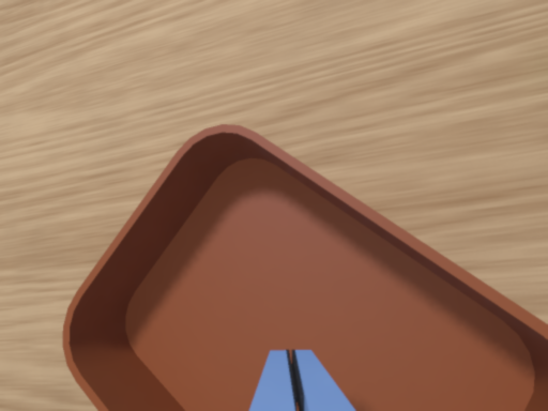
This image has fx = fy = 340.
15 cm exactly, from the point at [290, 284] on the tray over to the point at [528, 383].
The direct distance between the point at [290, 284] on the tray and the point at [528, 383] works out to 15 cm.
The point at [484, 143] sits 22.8 cm from the camera.
